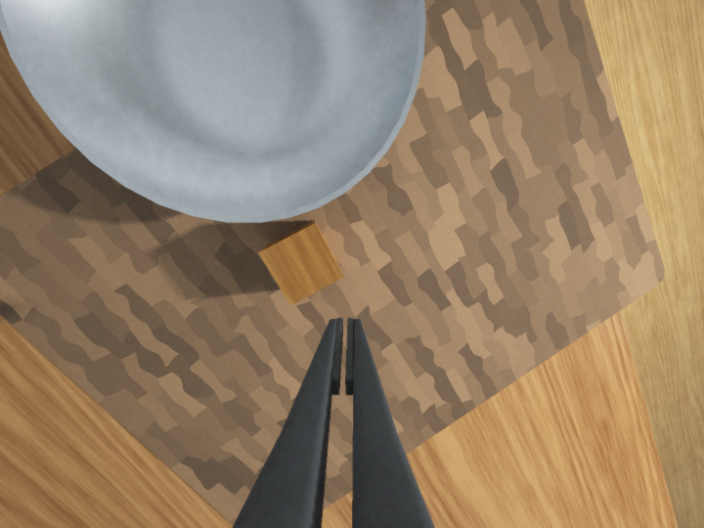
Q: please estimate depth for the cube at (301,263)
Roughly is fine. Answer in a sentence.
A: It's 14 cm away.
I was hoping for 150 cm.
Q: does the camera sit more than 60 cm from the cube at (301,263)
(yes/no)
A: no
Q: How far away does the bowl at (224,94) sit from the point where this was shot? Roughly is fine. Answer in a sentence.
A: The depth is 15 cm.
